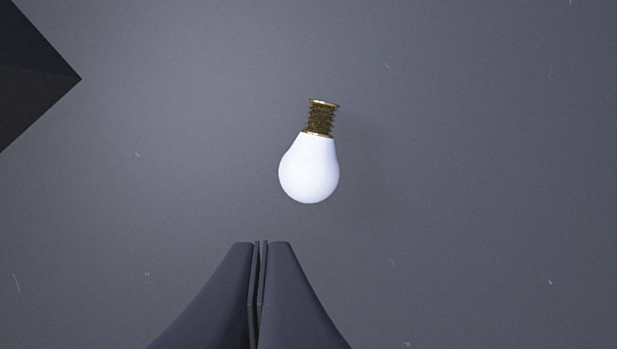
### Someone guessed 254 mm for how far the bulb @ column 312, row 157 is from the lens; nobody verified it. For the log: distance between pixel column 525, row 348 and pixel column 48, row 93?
234 mm.

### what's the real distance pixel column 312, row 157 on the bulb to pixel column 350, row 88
41 mm.

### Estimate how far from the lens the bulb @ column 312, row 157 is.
210 mm.

